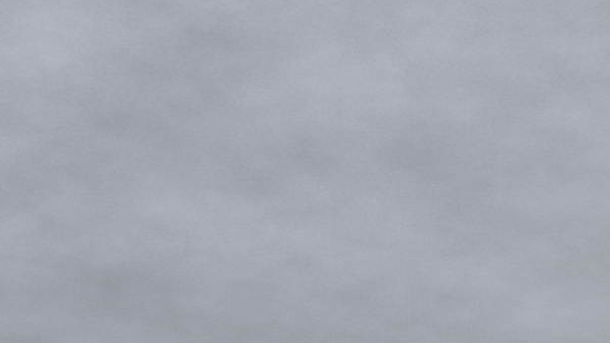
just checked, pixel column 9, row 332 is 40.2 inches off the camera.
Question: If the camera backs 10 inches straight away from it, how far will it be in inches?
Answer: 50.2 inches

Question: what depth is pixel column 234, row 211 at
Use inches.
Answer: ~37.3 inches

